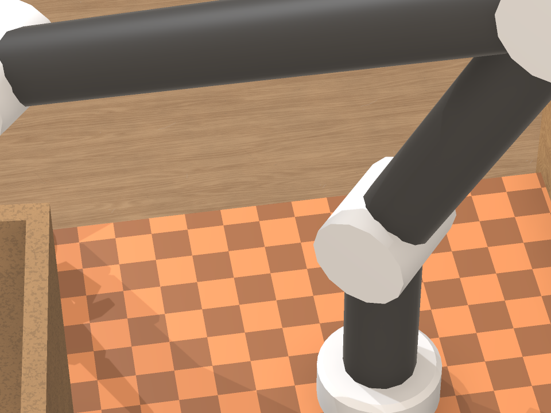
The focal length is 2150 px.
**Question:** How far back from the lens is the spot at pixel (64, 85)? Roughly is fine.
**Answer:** 1.3 metres

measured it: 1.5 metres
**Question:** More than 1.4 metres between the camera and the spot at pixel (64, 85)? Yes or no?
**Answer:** Yes

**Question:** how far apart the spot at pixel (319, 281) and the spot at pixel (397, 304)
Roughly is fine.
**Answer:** 0.2 metres

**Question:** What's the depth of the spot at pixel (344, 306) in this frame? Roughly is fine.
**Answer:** 1.6 metres

